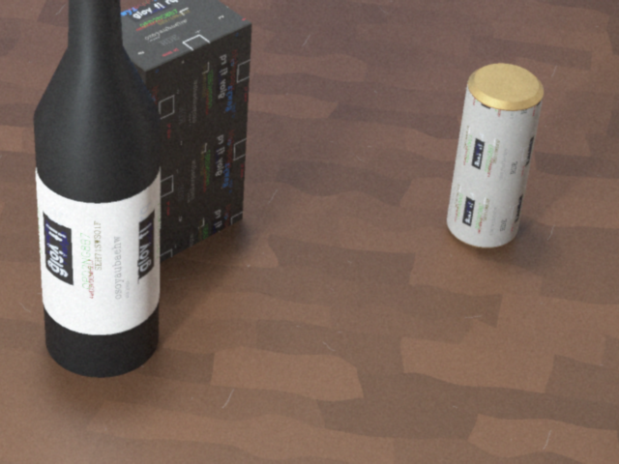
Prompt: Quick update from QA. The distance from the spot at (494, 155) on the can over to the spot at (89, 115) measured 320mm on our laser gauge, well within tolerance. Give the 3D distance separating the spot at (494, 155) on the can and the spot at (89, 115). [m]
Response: It's 0.32 m.

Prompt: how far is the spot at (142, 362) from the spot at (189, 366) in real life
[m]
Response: It comes to 0.031 m.

